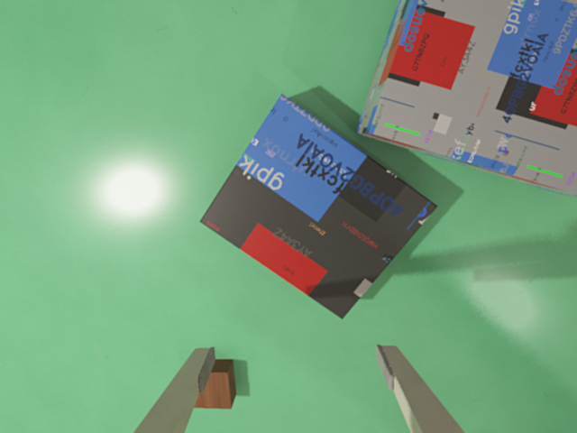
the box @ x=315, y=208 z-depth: 19.5 centimetres
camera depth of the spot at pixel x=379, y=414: 25.3 centimetres
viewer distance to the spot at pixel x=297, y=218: 19.7 centimetres
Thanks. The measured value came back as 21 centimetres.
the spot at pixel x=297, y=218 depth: 21 centimetres
